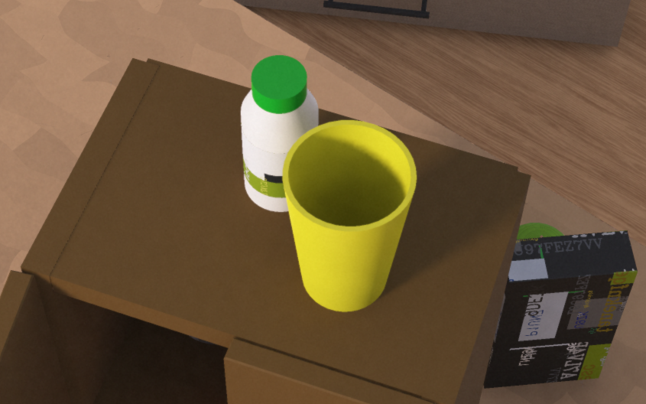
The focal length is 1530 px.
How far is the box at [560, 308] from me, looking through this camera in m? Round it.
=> It's roughly 1.16 metres from the lens.
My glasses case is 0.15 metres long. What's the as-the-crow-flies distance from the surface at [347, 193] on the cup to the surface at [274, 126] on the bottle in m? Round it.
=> Around 0.06 metres, point to point.
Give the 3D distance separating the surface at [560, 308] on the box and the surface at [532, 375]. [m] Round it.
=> Around 0.11 metres, point to point.
